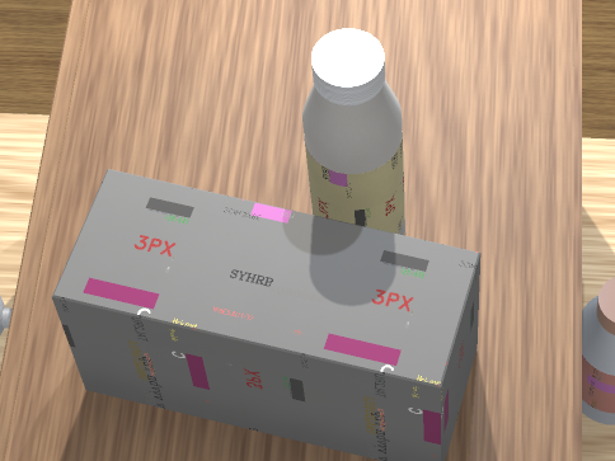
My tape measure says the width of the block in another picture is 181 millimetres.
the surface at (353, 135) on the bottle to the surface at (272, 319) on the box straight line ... 86 millimetres
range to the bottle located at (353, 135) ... 759 millimetres
